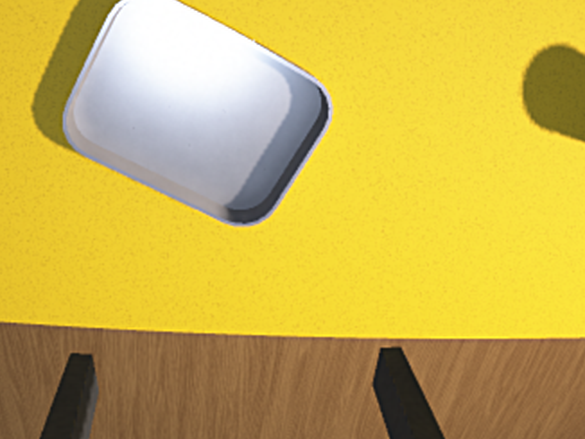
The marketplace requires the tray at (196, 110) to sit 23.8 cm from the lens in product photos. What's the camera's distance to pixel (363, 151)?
Around 41.5 cm.
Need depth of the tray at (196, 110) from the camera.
Around 37.9 cm.
